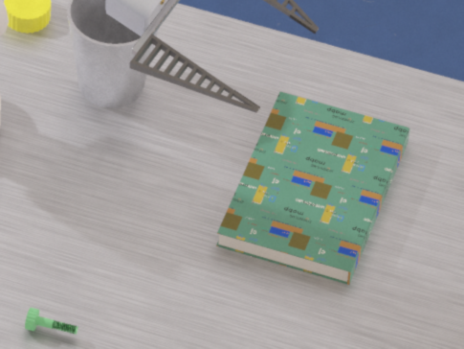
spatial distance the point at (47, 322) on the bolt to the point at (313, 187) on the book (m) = 0.28
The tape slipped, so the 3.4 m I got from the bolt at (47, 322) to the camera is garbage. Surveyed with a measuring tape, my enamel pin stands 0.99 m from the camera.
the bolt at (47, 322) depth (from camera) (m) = 3.58
